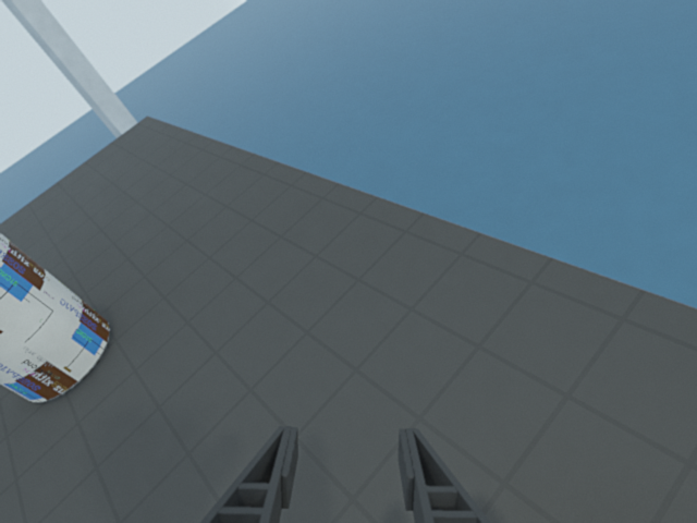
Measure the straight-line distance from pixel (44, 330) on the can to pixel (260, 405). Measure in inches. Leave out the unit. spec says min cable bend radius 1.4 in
6.3

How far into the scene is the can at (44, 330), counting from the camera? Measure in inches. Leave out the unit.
12.3

